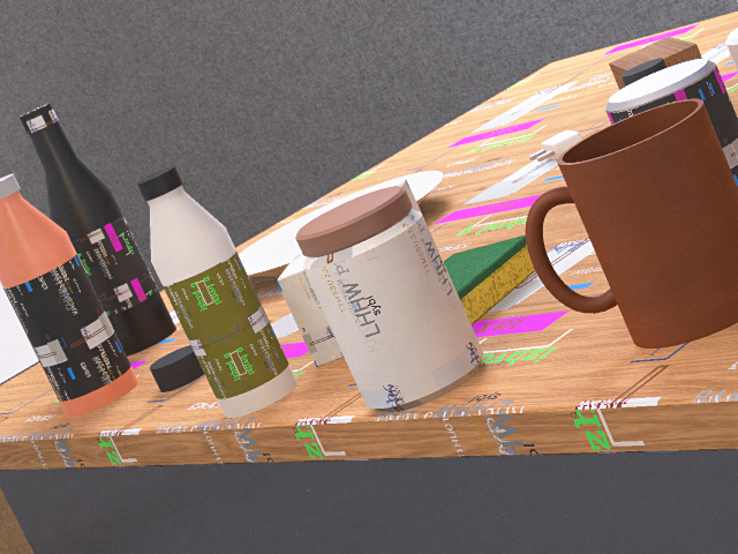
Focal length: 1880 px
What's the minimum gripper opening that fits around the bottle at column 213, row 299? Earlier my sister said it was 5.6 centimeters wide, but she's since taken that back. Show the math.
Distance ≈ 129.2 cm
Opposite edges: (172, 307), (245, 273)
Apparent span = sqrt((245 - 172)^2 + (307 - 273)^2) = 81 px
Actual span = distance * apparent span / focal length = 129.2 * 81 / 1880 = 5.6 cm
